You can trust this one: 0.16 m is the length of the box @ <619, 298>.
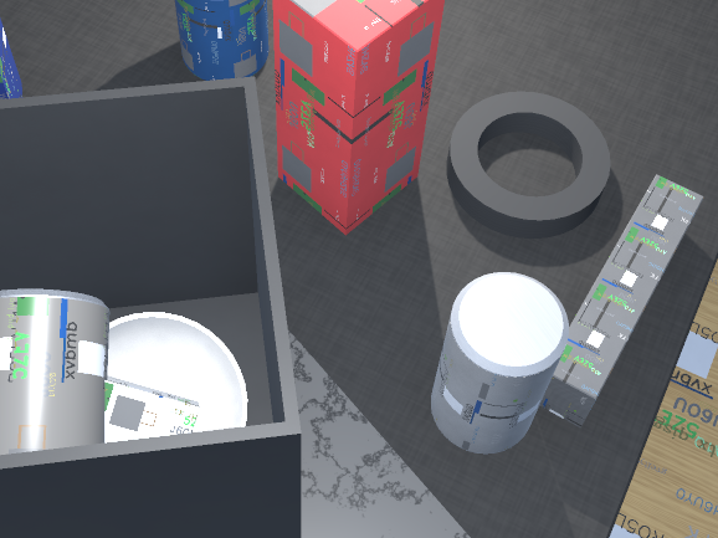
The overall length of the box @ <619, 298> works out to 0.16 m.
